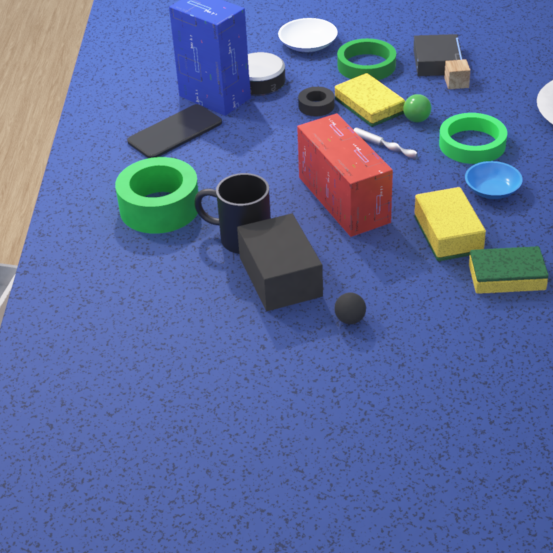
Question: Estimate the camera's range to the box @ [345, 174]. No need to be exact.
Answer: 150 cm

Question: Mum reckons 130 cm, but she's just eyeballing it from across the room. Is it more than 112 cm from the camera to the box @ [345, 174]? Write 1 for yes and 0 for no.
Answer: 1

